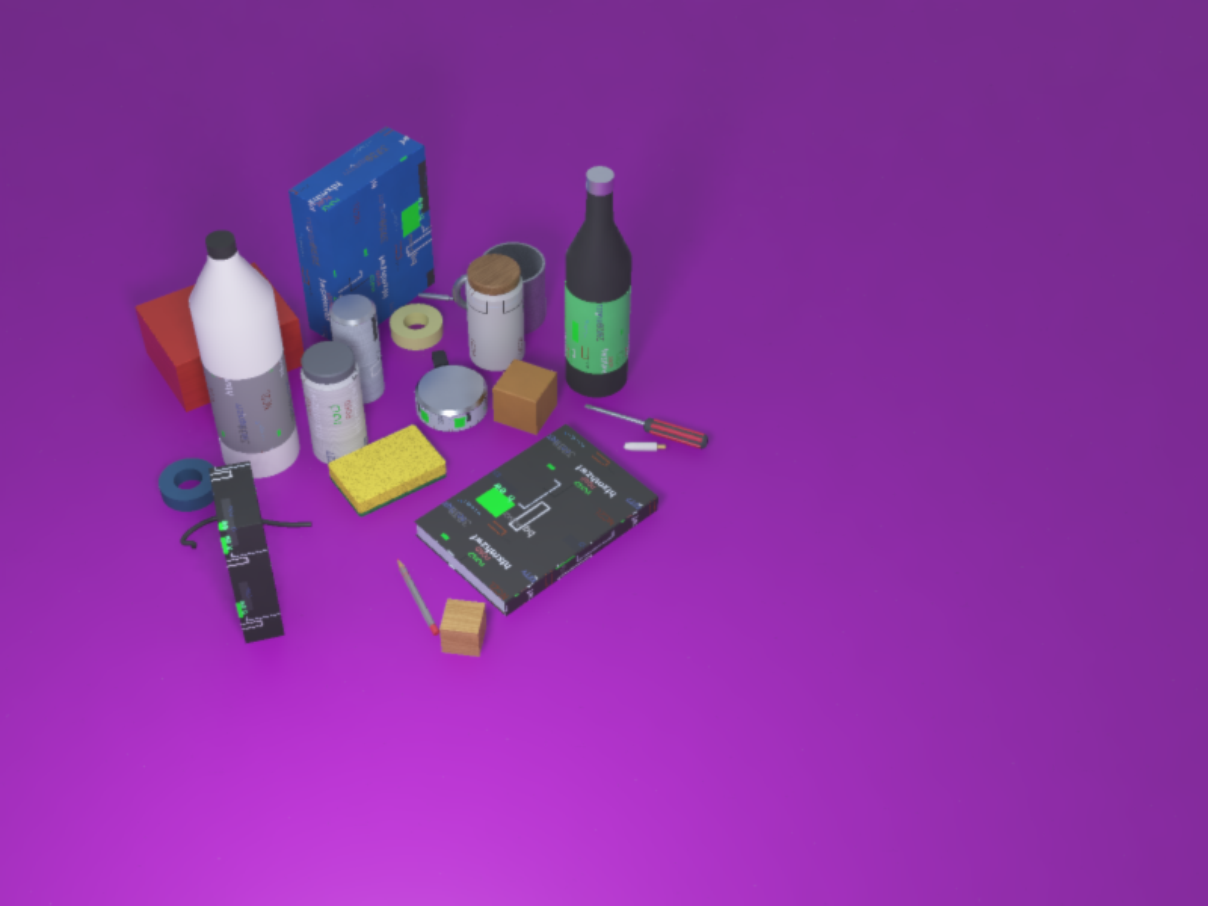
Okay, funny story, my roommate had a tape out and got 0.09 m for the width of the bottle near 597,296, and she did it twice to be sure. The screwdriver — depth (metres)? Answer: 2.31 m
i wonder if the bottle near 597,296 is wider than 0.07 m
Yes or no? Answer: Yes
